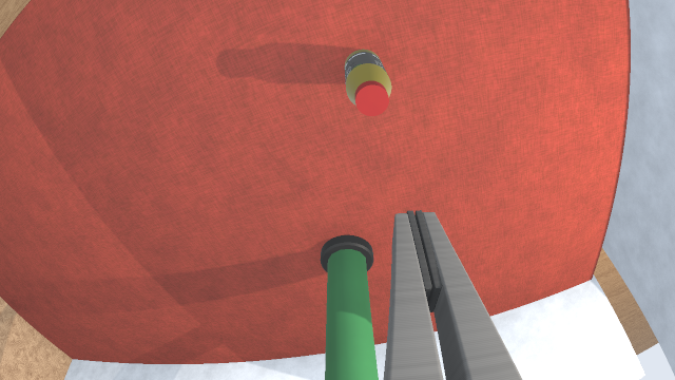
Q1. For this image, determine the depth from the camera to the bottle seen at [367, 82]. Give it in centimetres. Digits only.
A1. 29

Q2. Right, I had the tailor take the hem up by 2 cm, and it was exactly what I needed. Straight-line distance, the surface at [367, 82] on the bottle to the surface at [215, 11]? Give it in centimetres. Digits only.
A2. 21

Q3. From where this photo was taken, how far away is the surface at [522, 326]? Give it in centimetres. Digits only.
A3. 65

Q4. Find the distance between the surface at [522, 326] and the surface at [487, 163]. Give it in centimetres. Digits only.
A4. 45

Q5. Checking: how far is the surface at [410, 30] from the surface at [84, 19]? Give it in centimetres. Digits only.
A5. 43

